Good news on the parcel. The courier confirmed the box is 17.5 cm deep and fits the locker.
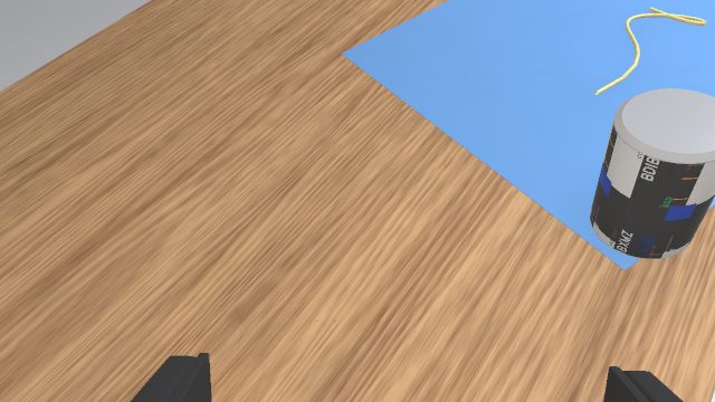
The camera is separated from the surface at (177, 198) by 52.6 cm.
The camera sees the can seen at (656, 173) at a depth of 30.9 cm.
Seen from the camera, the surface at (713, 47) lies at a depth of 52.4 cm.
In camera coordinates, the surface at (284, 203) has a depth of 48.9 cm.
